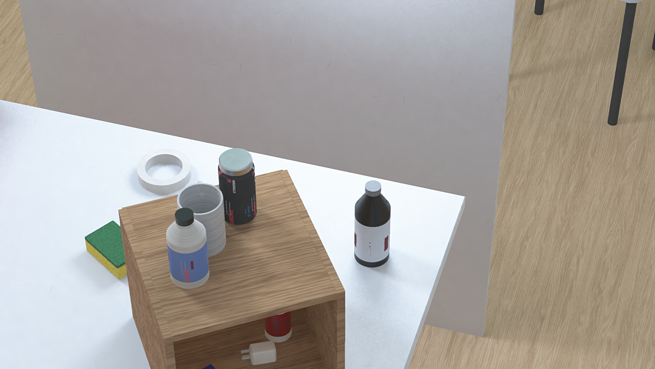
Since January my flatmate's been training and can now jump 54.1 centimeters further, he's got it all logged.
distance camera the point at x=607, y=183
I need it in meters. 4.26 m
